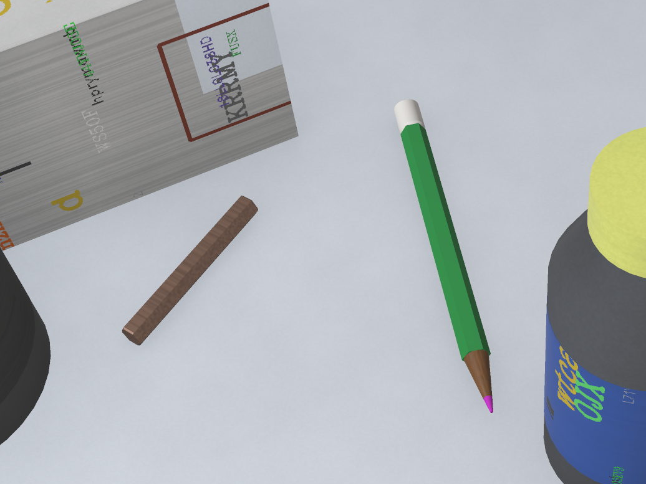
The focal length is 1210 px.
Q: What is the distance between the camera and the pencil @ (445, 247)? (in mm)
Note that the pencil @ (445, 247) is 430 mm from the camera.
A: 430 mm
